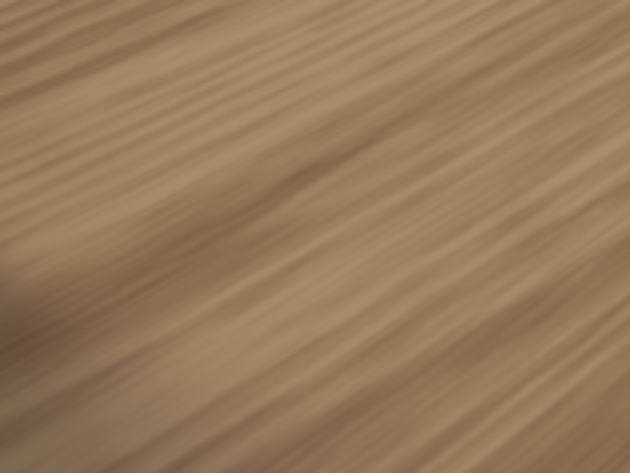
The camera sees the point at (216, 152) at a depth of 174 millimetres.
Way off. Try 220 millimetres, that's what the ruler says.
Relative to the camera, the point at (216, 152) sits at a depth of 220 millimetres.
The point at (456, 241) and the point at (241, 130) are 60 millimetres apart.
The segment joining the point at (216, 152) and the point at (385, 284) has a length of 55 millimetres.
